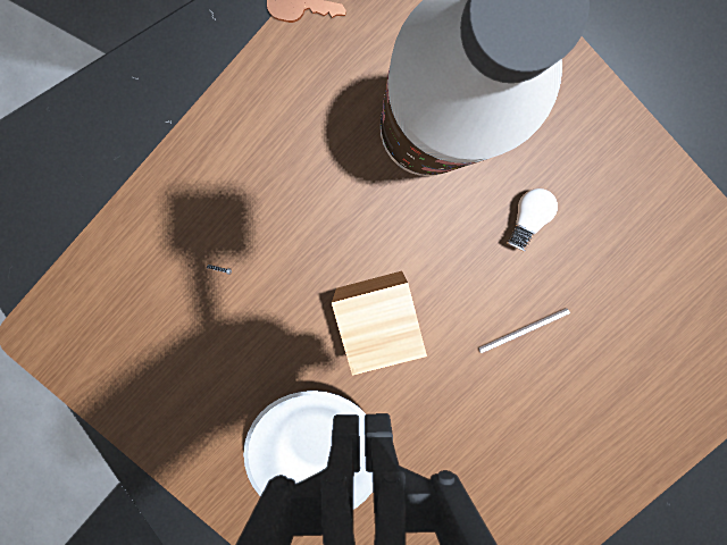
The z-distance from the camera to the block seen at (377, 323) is 28.3 cm.
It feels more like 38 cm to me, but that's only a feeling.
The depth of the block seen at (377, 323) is 28.3 cm.
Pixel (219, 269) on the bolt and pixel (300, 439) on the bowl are 13.6 cm apart.
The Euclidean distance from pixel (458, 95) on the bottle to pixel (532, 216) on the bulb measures 16.7 cm.
